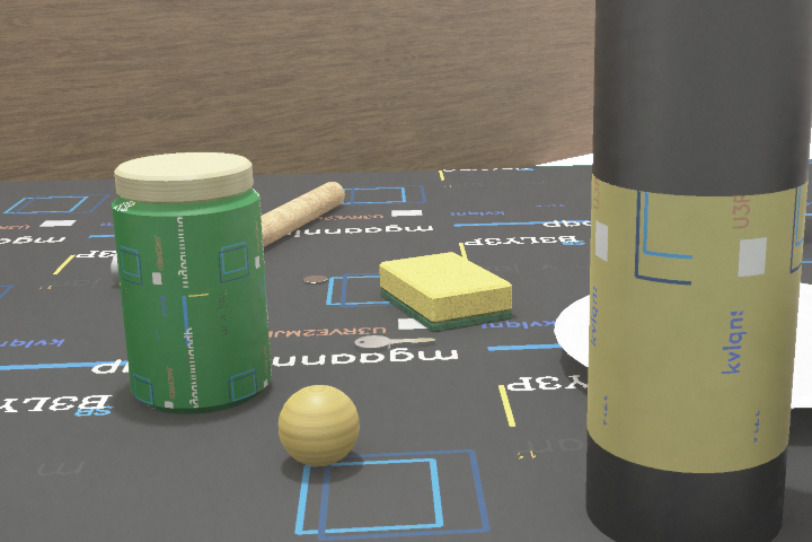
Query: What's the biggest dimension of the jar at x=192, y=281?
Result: Along its longest axis, the jar at x=192, y=281 measures 0.145 metres.
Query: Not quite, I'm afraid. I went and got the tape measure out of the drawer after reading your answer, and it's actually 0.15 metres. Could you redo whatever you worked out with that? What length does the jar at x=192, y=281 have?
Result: The longest visible dimension of the jar at x=192, y=281 is 0.15 metres.
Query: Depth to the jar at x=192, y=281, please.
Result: The camera sees the jar at x=192, y=281 at a depth of 0.612 metres.
